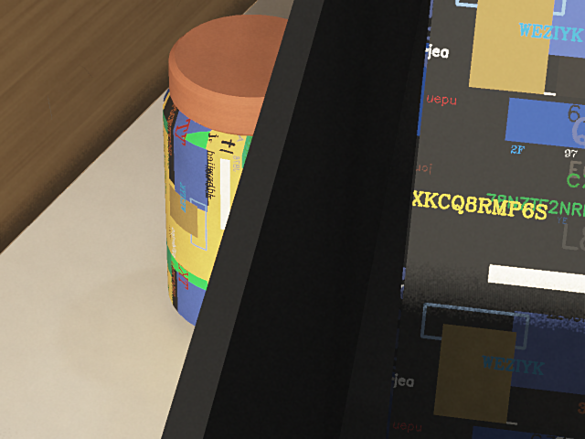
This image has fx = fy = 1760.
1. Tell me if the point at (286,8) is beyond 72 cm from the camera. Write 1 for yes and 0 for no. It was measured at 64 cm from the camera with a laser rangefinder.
0
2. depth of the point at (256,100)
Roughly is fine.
~44 cm
